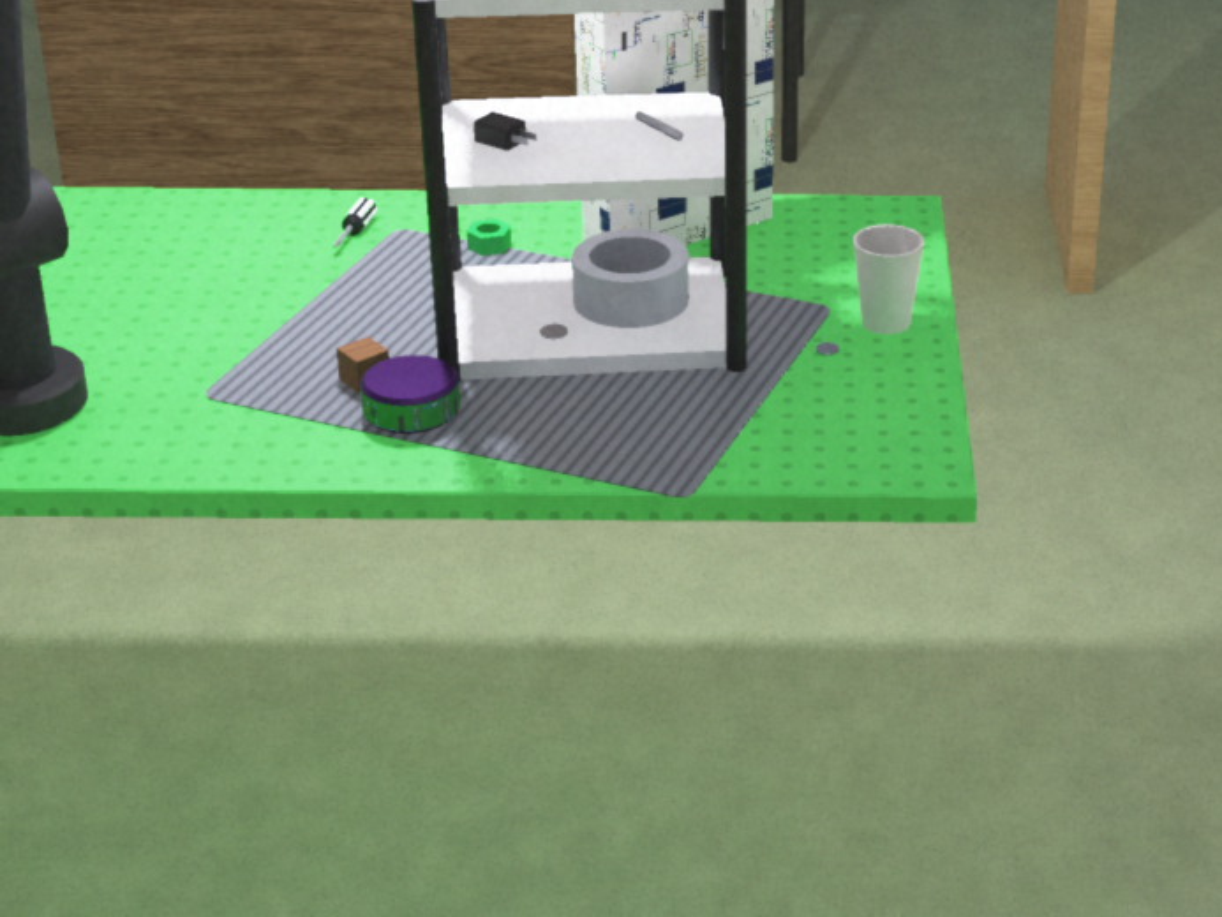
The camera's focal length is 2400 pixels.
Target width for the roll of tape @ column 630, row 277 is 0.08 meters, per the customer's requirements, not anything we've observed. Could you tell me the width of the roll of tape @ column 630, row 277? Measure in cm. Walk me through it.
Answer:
Depth ≈ 221.1 cm
Opposite edges: (572, 278), (688, 278)
Apparent span = 688 - 572 = 116 px
Physical span = depth * apparent span / focal length = 221.1 * 116 / 2400 = 10.7 cm
